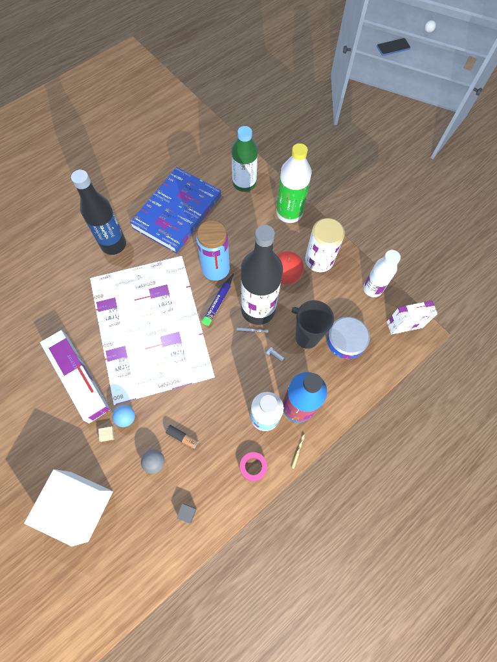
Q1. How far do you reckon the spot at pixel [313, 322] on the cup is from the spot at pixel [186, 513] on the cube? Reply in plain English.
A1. Straight-line distance, the spot at pixel [313, 322] on the cup to the spot at pixel [186, 513] on the cube: 44.6 centimetres.

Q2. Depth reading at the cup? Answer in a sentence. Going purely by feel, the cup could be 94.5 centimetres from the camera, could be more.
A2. The camera depth at the cup is 94.7 centimetres.

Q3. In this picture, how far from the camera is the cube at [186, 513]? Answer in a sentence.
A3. In camera coordinates, the cube at [186, 513] has a depth of 81.8 centimetres.

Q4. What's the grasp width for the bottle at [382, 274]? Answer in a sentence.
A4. The span of the bottle at [382, 274] from edge to edge is 4.3 centimetres.

